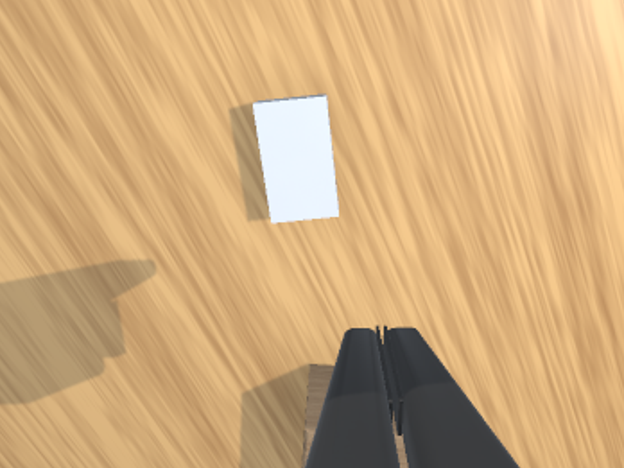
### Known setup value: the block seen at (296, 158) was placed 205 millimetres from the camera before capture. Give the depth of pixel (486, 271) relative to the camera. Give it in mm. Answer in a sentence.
That's 239 millimetres.

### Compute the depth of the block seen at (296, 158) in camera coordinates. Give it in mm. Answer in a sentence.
The stated value is 205 millimetres.

